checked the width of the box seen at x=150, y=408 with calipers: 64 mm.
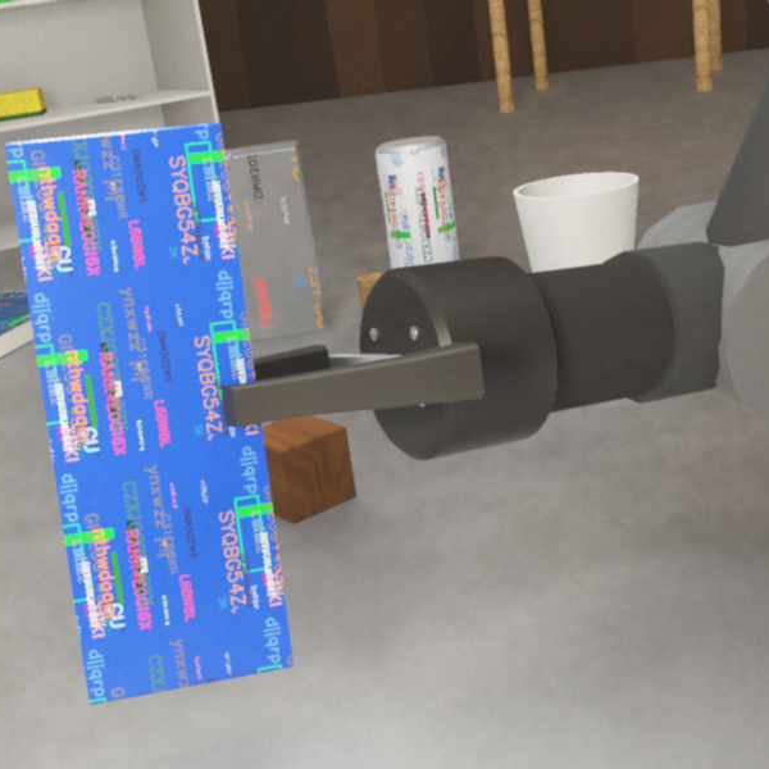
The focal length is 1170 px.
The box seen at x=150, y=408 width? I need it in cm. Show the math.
Actual span ~ 6.4 cm (from the question)
Answer: 6.4 cm
